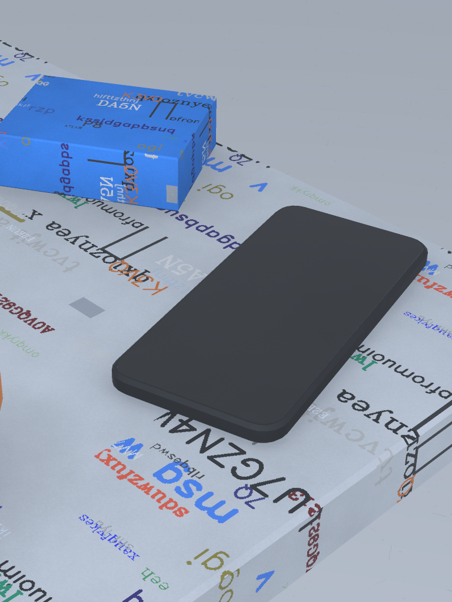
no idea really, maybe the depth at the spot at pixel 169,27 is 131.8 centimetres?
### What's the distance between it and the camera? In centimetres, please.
275

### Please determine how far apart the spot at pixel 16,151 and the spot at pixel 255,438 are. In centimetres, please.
20.9

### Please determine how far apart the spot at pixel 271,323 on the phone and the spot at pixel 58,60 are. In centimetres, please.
218.3

